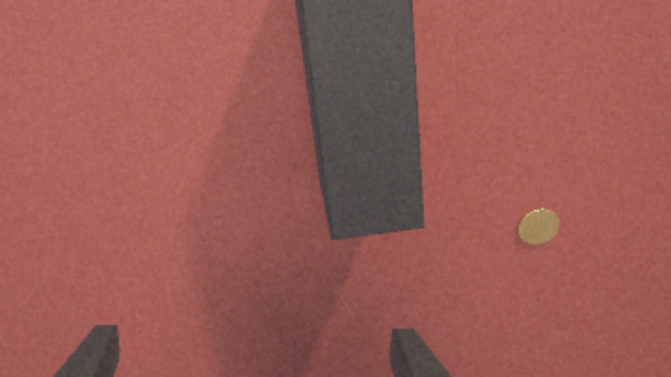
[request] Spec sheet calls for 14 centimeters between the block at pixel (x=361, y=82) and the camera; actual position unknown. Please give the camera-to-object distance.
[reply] about 17.7 centimeters
